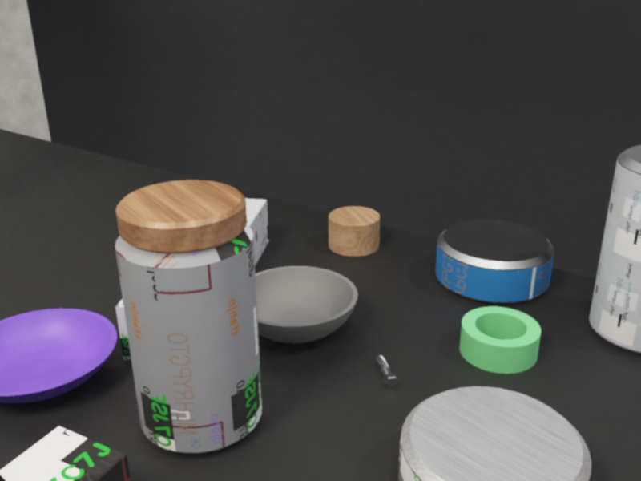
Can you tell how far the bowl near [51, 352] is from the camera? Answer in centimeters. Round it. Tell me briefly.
Roughly 44 cm.
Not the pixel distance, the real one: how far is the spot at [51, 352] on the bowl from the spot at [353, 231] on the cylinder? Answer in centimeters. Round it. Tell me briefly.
I'd say 25 cm.
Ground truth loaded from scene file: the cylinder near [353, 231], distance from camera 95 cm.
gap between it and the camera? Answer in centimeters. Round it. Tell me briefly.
From what you told me, 95 cm.
